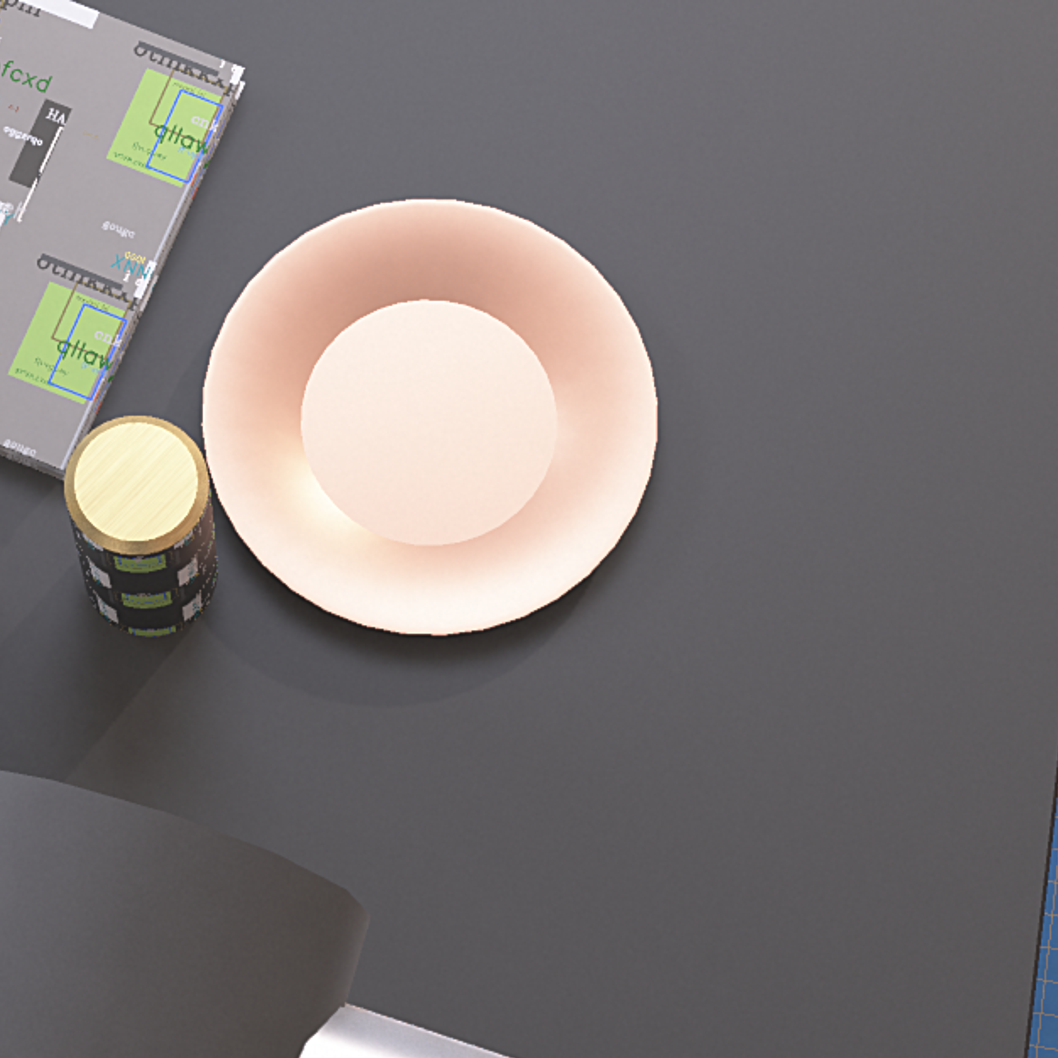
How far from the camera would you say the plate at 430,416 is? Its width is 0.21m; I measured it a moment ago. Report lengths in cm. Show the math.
Real span ≈ 21.0 cm (as stated)
Edges: (203, 416), (656, 416)
Apparent span = 656 - 203 = 453 px
Focal length ≈ 3880 px
Depth = focal length * real span / apparent span = 3880 * 21.0 / 453 = 179.9 cm
